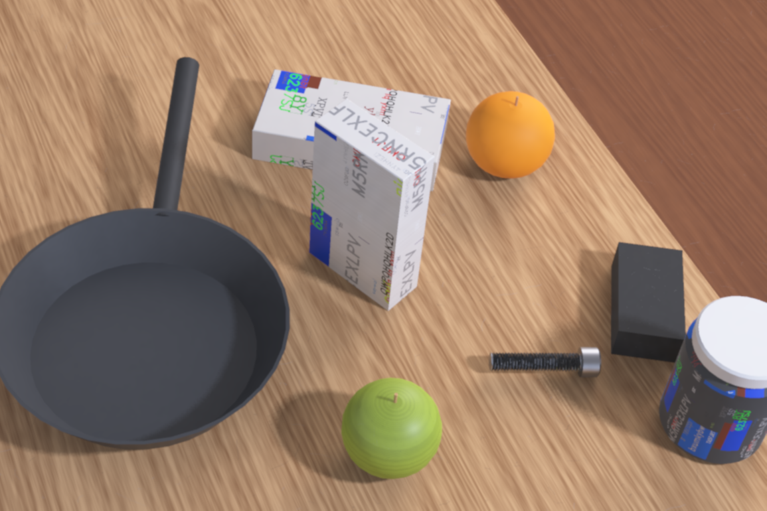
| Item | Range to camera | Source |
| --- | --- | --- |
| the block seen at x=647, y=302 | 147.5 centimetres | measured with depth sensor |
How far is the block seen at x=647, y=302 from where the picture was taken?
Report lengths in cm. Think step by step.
Distance from the camera = 147.5 cm (as stated)
There's nothing to calculate: the depth is 147.5 cm.
